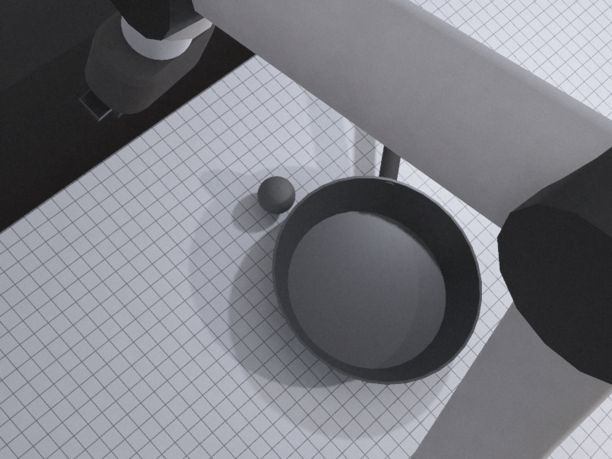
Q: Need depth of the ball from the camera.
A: 110.7 cm
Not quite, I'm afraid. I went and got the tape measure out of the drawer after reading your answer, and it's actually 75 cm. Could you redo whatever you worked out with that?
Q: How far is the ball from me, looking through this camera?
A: 75 cm
